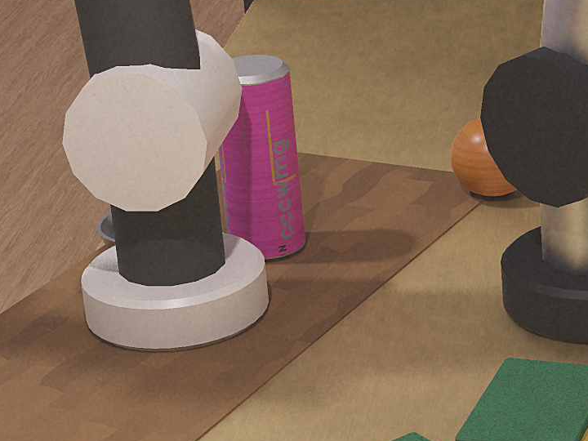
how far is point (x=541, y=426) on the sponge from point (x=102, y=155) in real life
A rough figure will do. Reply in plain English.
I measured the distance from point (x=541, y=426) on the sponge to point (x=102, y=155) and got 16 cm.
Using the given value, 16 cm.
